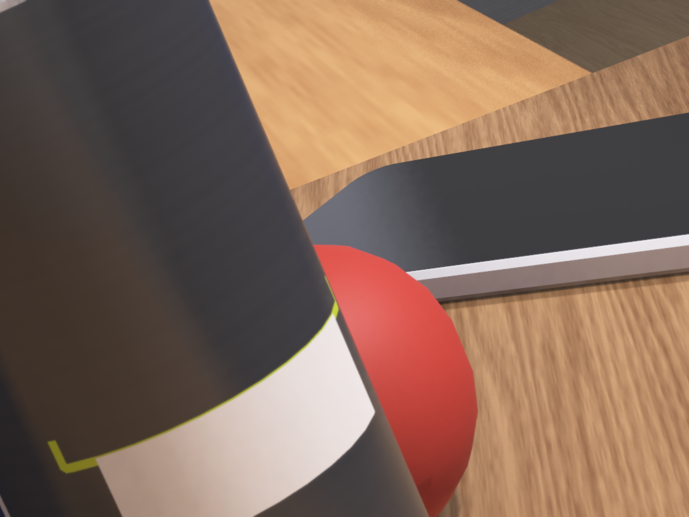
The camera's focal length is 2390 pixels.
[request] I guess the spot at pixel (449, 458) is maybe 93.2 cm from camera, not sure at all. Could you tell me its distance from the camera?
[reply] Approx. 40.7 cm.
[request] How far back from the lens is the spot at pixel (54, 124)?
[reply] Approx. 28.9 cm.
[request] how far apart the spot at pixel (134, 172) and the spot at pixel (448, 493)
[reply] Approx. 13.6 cm.
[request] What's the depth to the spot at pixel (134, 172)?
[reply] Approx. 29.3 cm.
